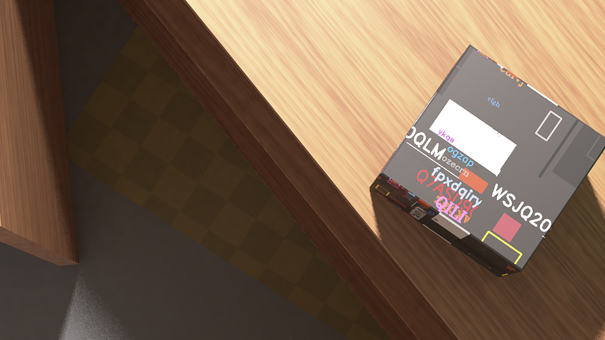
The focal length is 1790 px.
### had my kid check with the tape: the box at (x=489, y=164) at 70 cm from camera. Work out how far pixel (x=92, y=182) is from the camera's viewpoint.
112.3 cm.

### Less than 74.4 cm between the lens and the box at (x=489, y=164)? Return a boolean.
true

